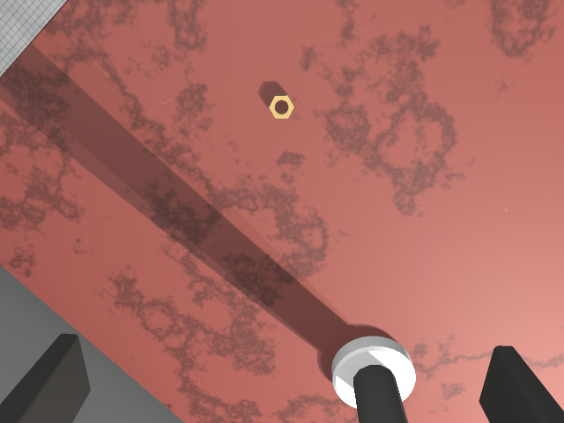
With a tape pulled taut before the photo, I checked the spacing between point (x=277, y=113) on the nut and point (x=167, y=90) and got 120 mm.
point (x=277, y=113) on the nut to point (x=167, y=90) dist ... 120 mm
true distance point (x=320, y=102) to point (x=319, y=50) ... 52 mm
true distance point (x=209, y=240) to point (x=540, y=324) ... 430 mm
